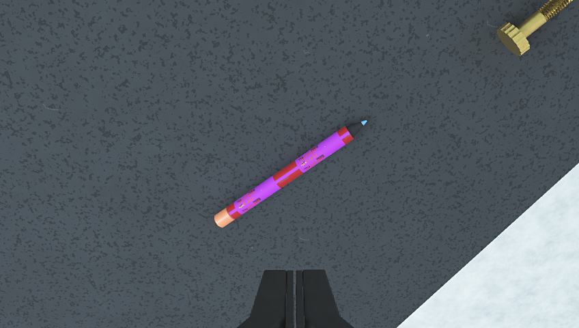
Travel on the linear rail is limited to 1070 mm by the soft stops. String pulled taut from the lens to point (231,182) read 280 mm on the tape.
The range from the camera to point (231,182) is 280 mm.
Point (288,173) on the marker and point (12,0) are 173 mm apart.
